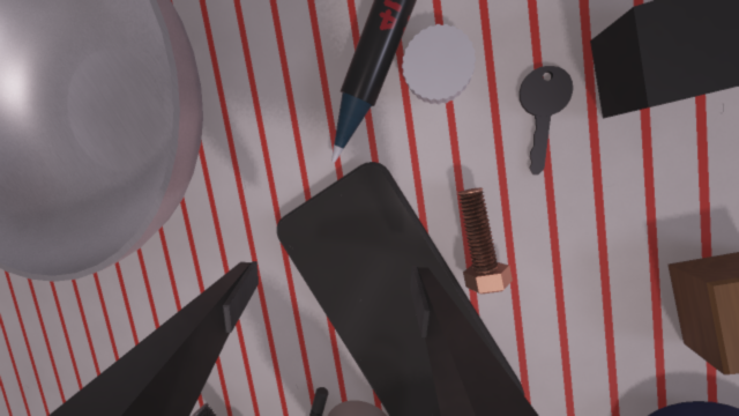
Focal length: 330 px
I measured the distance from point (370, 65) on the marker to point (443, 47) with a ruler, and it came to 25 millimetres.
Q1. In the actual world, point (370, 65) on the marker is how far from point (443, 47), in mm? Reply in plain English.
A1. Straight line: 25 millimetres.

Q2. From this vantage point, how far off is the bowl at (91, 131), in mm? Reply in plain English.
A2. Depth: 153 millimetres.

